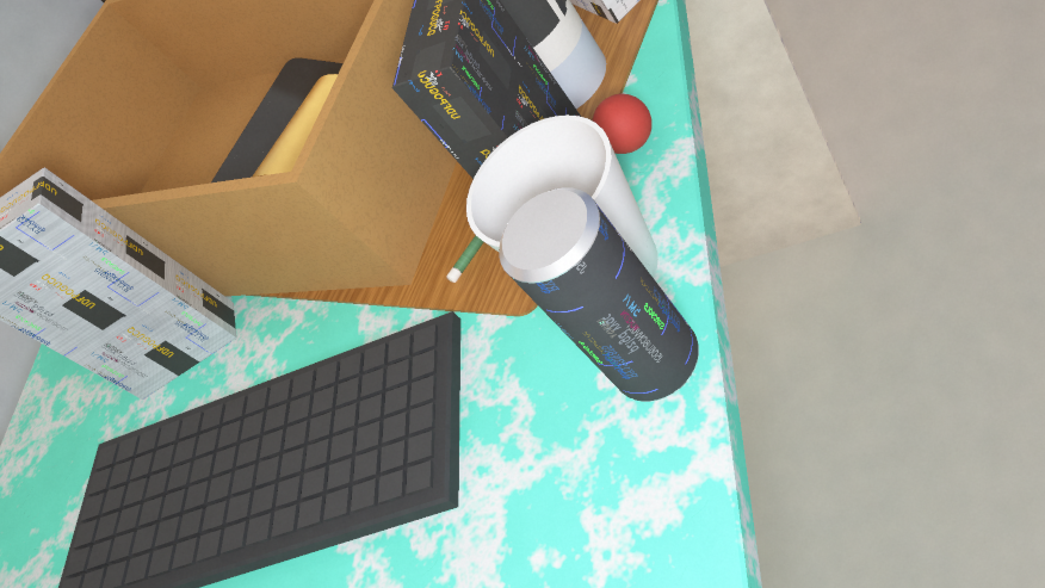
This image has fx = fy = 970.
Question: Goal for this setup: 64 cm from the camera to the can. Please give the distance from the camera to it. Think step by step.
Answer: Real size ≈ 5.1 cm
Edge pixels: (563, 332), (639, 260)
Size in the image = √((639 - 563)² + (332 - 260)²) = 105 px
Distance from the camera = focal length · real size / size in the image = 970 · 5.1 / 105 = 47.1 cm
